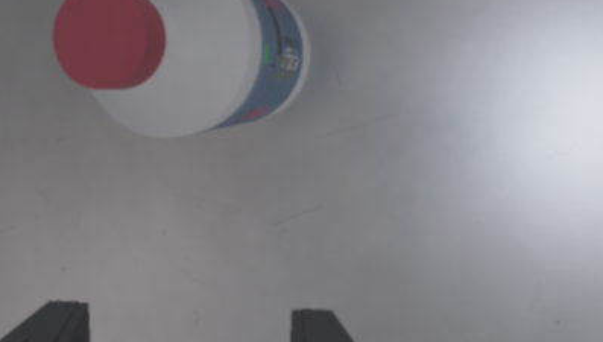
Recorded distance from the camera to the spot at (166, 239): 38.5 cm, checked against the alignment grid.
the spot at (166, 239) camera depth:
38.5 cm
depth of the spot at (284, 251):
36.9 cm
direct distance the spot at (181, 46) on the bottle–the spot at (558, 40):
19.7 cm
